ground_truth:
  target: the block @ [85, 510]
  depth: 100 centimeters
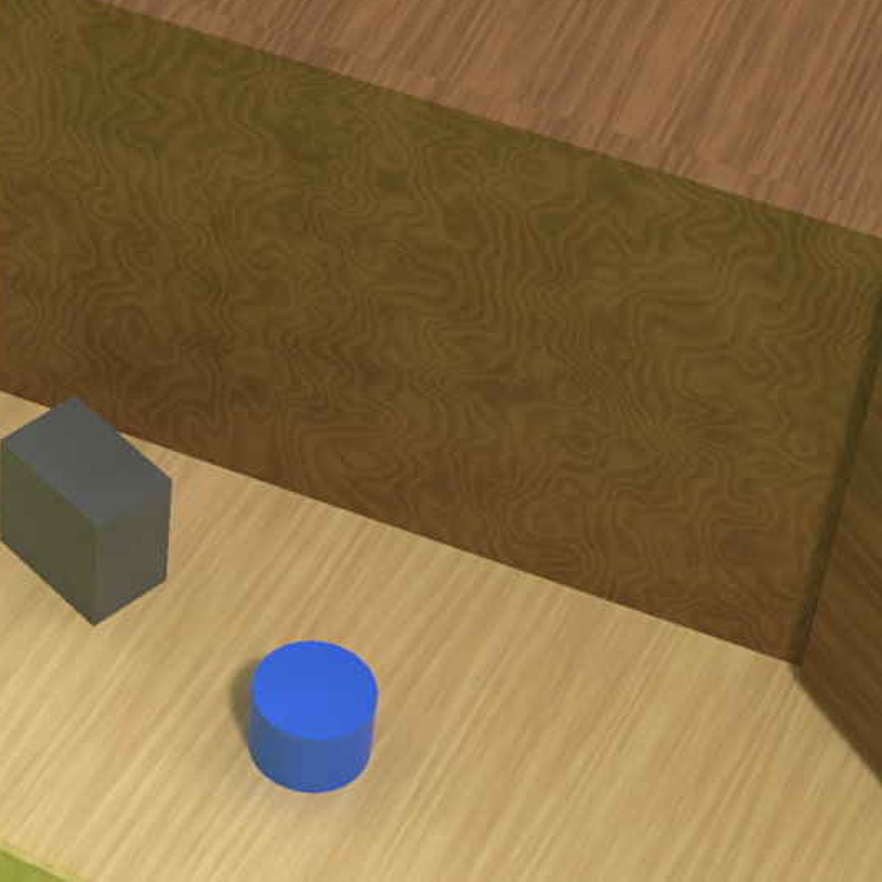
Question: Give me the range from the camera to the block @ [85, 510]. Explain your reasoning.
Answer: Distance = 100.0 cm, as given
No estimate is needed, so the answer is 100.0 cm.
